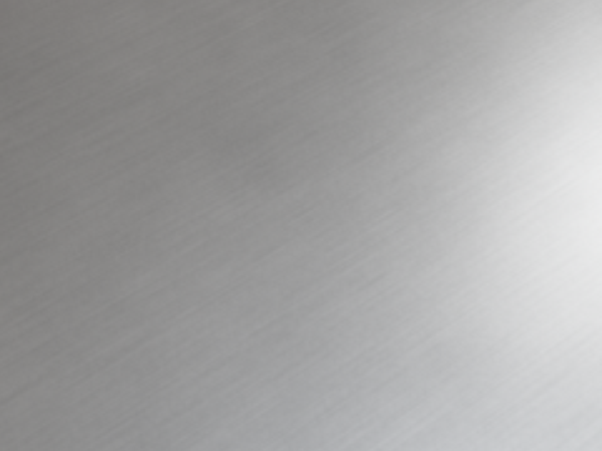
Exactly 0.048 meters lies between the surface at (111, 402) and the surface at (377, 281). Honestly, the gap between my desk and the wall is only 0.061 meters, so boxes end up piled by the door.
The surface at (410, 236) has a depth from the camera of 0.182 meters.
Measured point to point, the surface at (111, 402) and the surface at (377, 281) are 0.048 meters apart.
